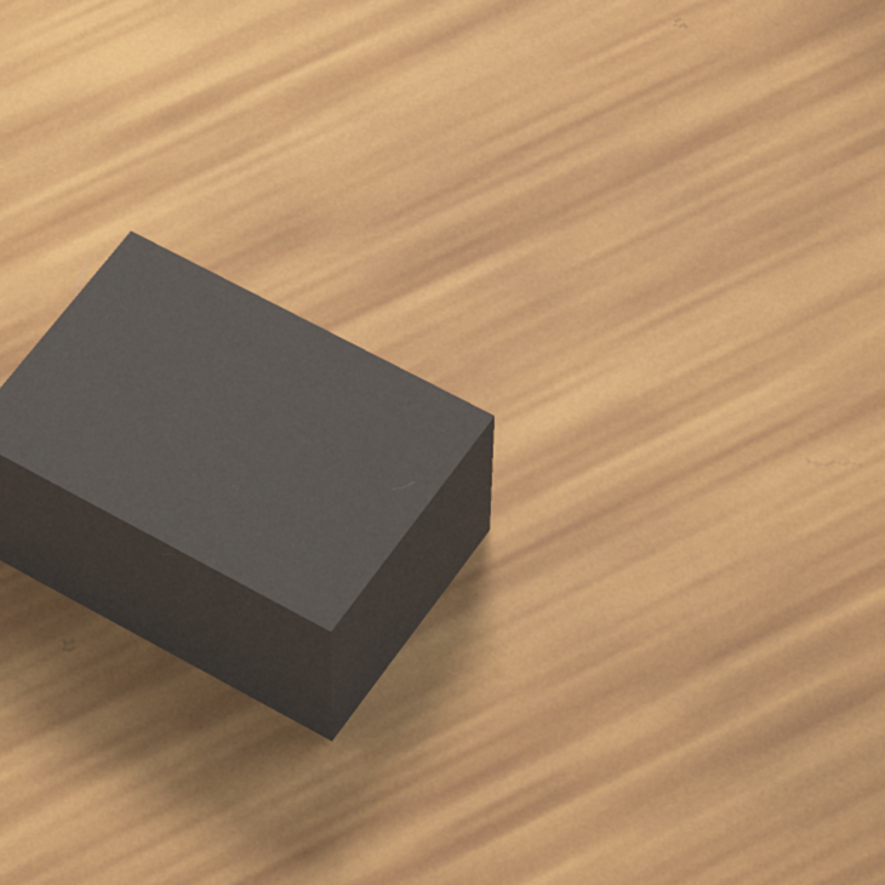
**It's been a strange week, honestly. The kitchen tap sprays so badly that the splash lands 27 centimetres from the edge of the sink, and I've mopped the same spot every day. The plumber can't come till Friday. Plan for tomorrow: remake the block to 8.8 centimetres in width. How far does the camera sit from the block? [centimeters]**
The depth is 65.6 centimetres.

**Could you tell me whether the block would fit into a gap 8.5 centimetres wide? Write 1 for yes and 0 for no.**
1

